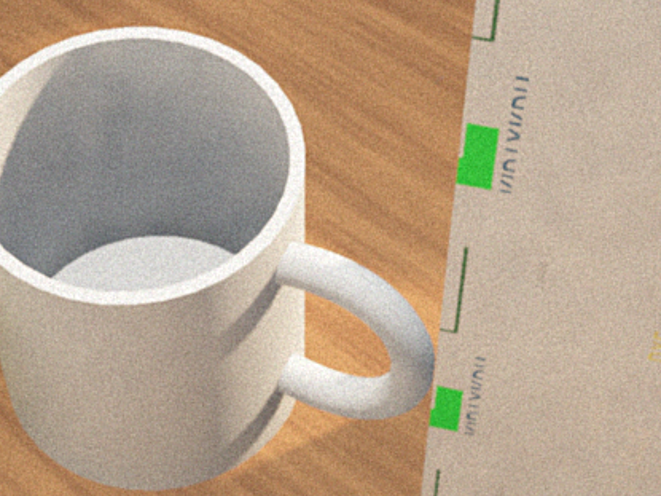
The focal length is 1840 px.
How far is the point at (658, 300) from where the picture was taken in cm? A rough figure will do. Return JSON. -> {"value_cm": 33}
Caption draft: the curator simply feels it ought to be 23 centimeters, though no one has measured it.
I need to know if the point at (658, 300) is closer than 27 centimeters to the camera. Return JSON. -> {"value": false}
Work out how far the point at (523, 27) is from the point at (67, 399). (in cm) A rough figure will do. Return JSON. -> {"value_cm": 18}
